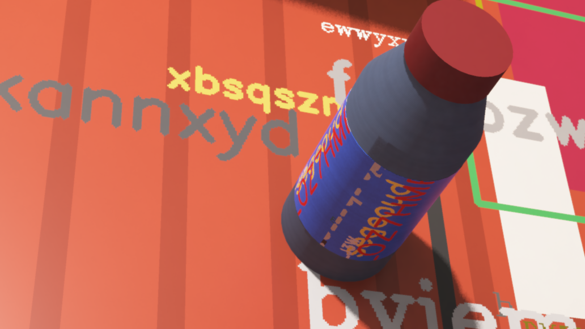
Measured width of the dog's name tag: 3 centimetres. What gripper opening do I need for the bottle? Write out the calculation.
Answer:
Distance from the camera ≈ 35.4 cm
Edge pixels: (344, 100), (451, 179)
Apparent size = sqrt((451 - 344)^2 + (179 - 100)^2) = 133 px
Focal length ≈ 1110 px
Physical size = distance from the camera * apparent size / focal length = 35.4 * 133 / 1110 = 4.2 cm
